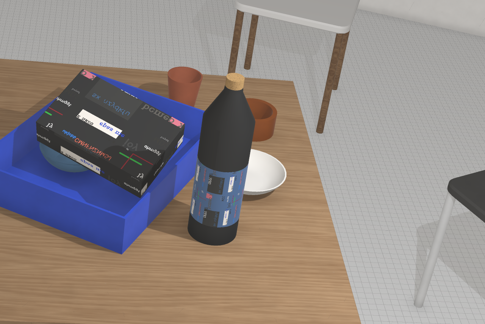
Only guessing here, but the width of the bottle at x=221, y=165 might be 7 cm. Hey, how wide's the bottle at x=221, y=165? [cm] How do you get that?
Depth ≈ 170.7 cm
Opposite edges: (197, 155), (248, 162)
Apparent size = √((248 - 197)² + (162 - 155)²) = 51 px
Focal length ≈ 1020 px
Physical size = depth × apparent size / focal length = 170.7 × 51 / 1020 = 8.5 cm
